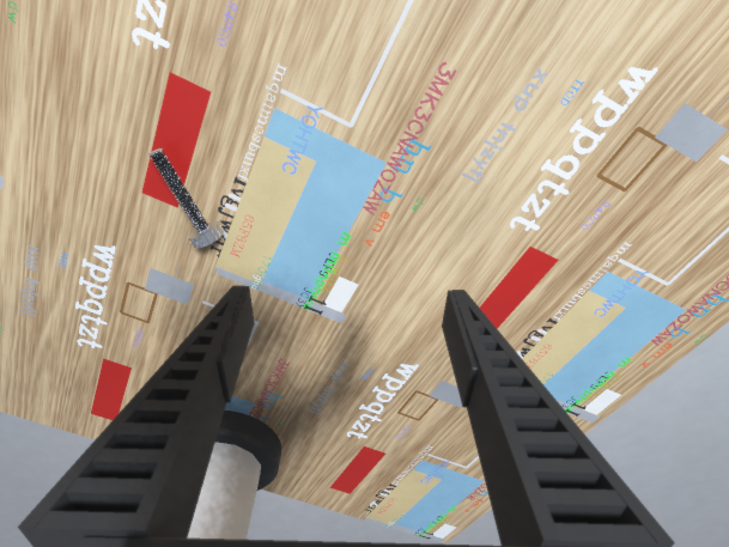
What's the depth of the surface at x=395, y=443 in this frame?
The camera is 364 mm from the surface at x=395, y=443.
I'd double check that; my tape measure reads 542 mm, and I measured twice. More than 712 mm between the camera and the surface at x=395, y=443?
no
